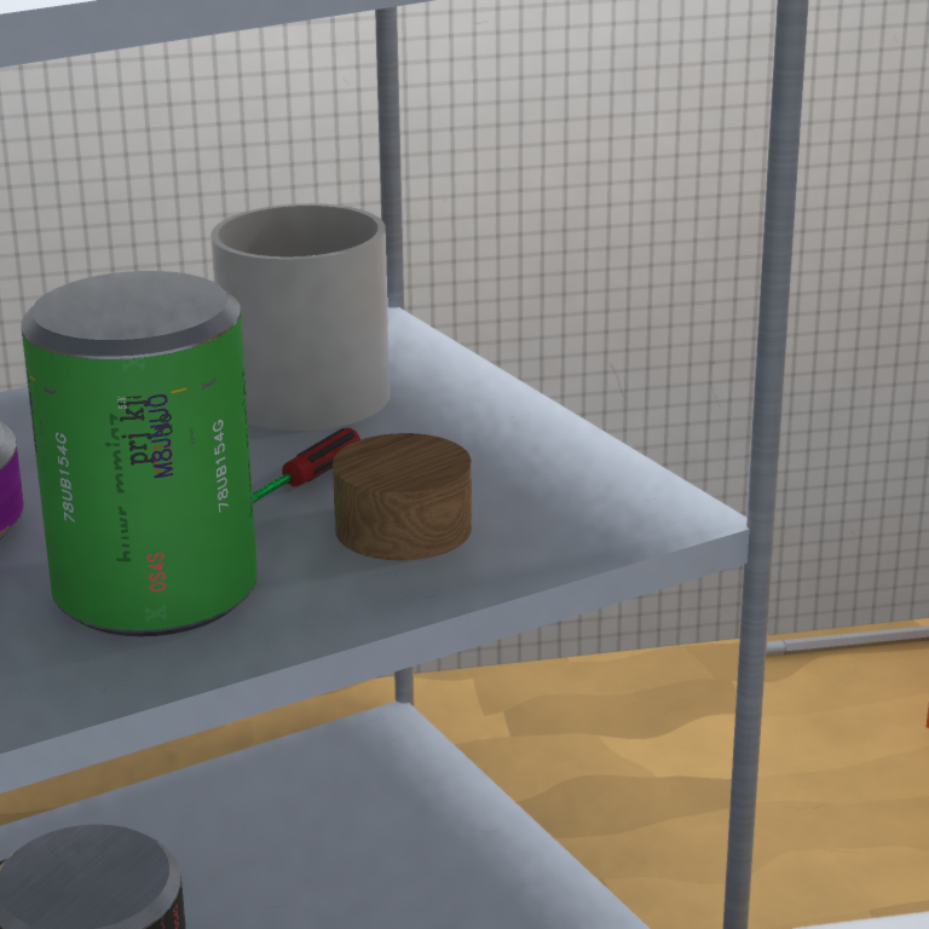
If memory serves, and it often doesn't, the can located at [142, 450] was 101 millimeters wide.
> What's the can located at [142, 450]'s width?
about 72 millimeters
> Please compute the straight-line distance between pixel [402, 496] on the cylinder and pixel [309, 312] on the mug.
about 127 millimeters
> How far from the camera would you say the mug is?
about 797 millimeters
